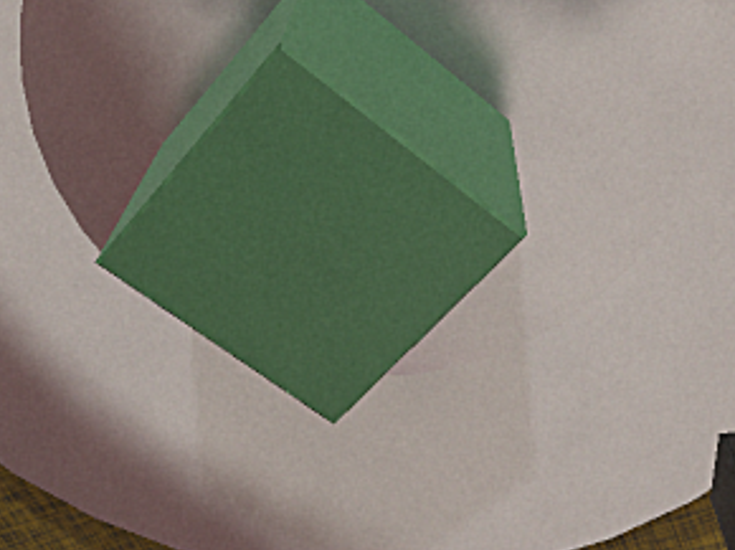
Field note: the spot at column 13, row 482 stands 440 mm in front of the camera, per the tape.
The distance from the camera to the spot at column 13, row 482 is 440 mm.
